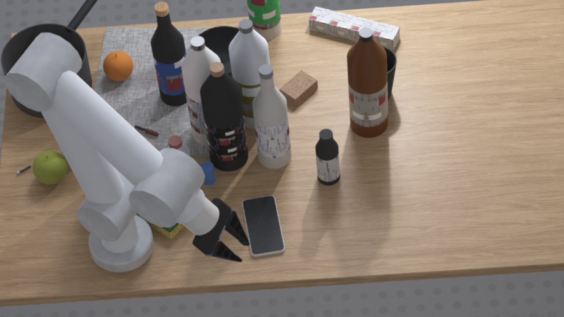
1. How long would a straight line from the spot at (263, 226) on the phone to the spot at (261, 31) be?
It comes to 0.56 m.
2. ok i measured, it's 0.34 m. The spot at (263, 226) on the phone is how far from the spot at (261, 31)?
Based on your figure, 0.34 m.
